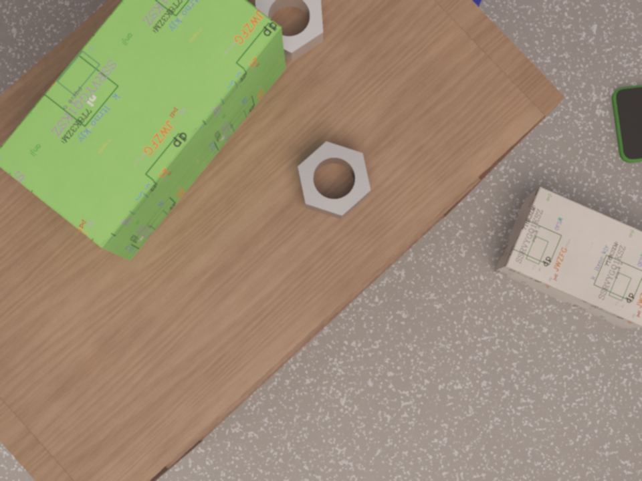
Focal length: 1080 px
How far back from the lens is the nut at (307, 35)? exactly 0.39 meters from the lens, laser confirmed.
0.39 meters

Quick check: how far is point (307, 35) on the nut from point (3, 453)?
0.432 meters

